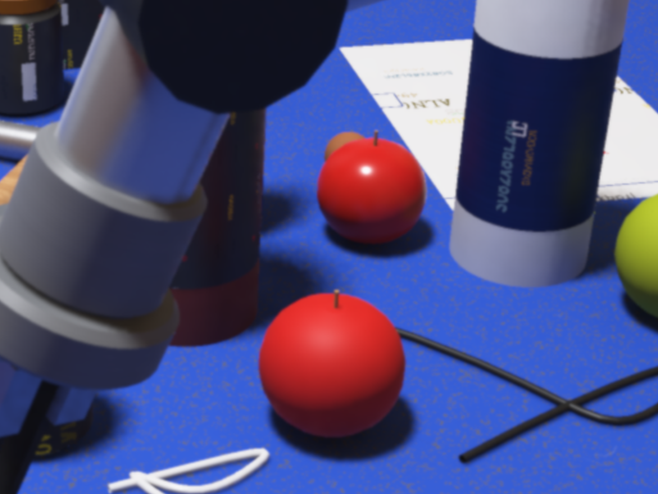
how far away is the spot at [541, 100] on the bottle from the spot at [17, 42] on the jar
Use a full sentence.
The direct distance between the spot at [17, 42] on the jar and the spot at [541, 100] on the bottle works out to 41.5 centimeters.

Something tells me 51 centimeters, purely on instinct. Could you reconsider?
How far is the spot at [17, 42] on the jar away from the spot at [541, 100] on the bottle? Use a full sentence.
Measured in 3D, the distance from the spot at [17, 42] on the jar to the spot at [541, 100] on the bottle is 41.5 centimeters.

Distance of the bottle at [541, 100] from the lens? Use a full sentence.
The depth of the bottle at [541, 100] is 89.6 centimeters.

